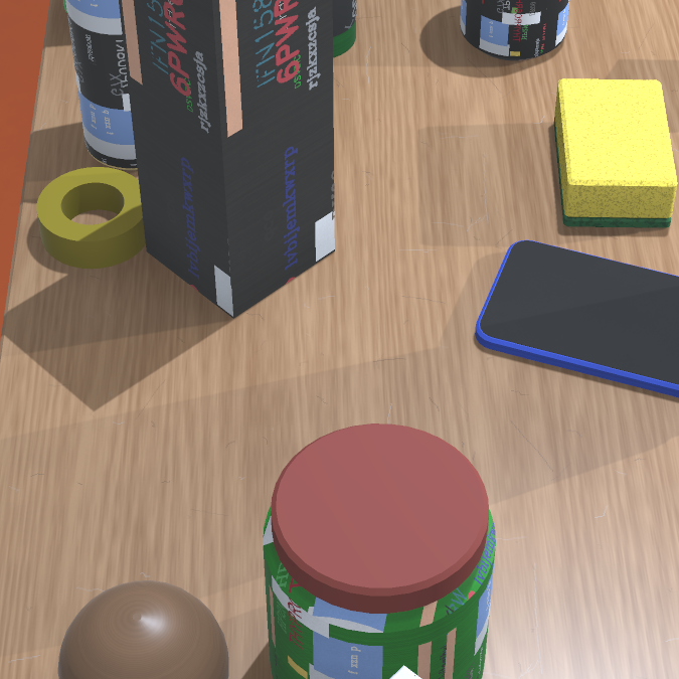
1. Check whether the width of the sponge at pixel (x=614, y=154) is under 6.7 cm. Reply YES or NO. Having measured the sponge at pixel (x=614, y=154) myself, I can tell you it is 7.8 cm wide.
NO
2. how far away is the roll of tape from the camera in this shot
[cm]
116.7
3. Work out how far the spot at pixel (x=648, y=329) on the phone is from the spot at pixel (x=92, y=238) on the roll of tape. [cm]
36
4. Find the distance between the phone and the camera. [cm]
114.3
